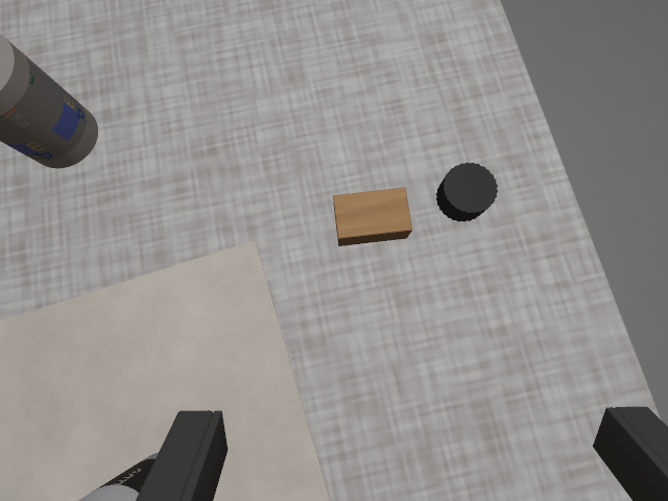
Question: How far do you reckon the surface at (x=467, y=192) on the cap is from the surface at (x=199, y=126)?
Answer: Approx. 21.9 centimeters.

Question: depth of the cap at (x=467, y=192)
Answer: Approx. 27.2 centimeters.

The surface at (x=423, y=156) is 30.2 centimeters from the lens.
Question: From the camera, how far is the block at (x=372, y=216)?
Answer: Approx. 26.5 centimeters.

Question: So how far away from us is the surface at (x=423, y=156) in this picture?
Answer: 30.2 centimeters.

